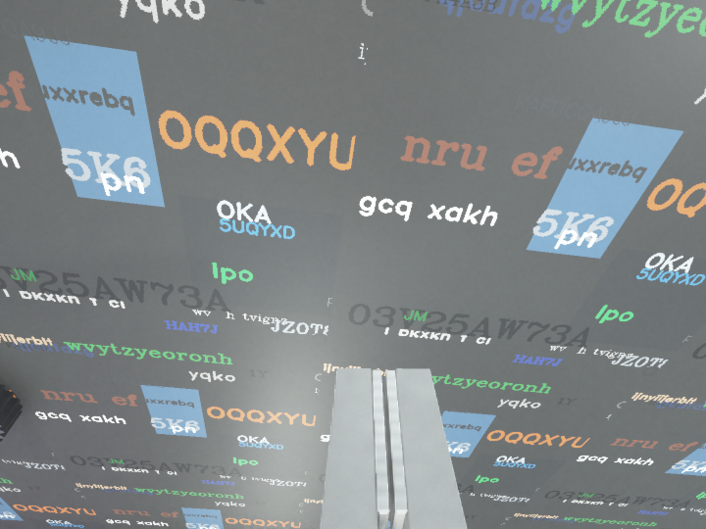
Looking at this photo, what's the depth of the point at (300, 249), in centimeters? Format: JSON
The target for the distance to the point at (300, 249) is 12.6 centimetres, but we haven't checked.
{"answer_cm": 14.4}

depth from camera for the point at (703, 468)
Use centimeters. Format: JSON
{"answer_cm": 24.4}

